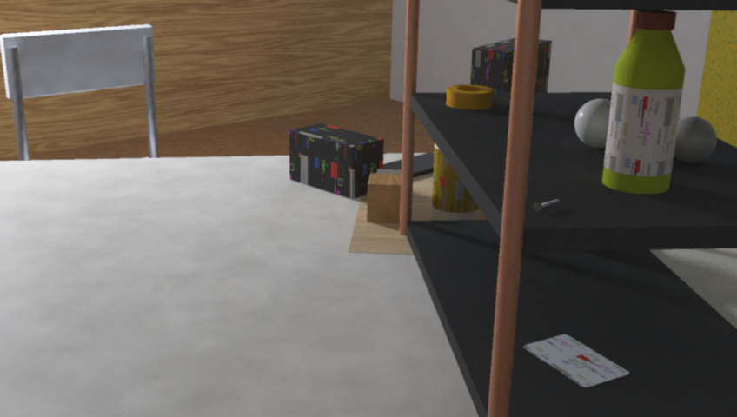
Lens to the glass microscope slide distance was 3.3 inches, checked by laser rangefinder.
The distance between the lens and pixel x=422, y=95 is 42.2 inches.
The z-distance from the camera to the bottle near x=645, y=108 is 26.9 inches.
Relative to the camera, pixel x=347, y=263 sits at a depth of 41.4 inches.
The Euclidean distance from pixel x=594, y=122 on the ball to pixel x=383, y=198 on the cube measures 16.5 inches.
